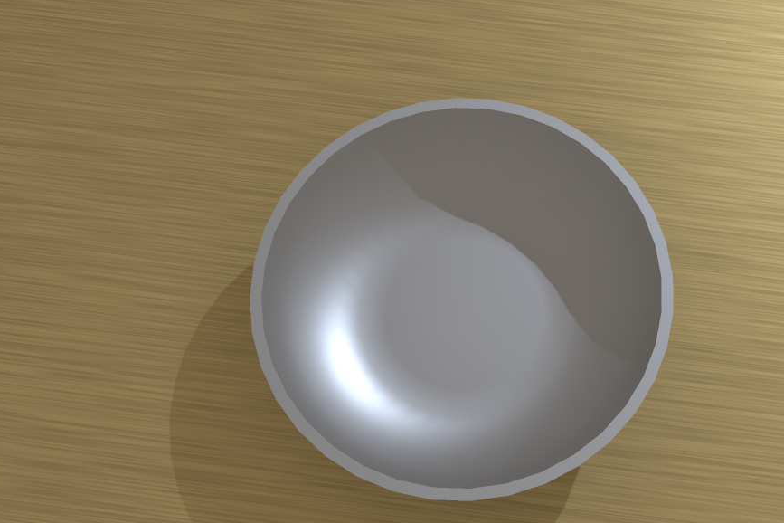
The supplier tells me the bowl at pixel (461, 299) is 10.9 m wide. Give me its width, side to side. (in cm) Roughly 10.9 cm. The 10.9 m figure must have the wrong number or unit.
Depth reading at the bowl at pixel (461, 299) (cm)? 38.4 cm
